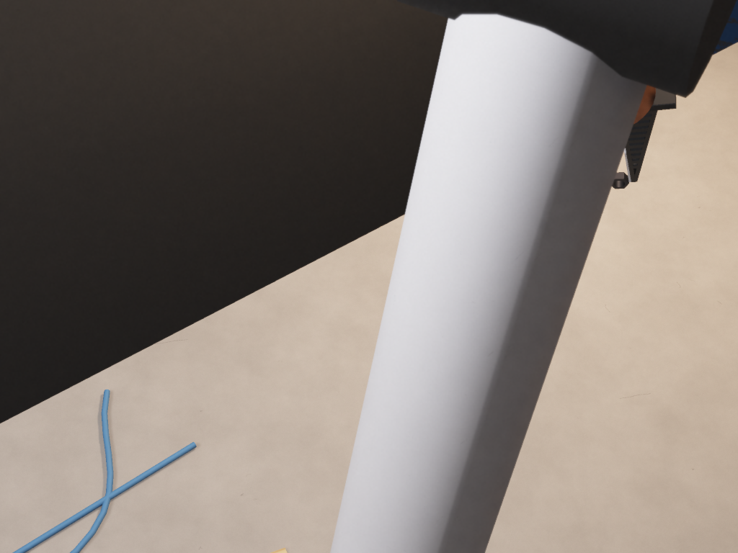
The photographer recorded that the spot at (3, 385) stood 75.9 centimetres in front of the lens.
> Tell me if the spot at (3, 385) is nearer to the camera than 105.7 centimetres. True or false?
True.
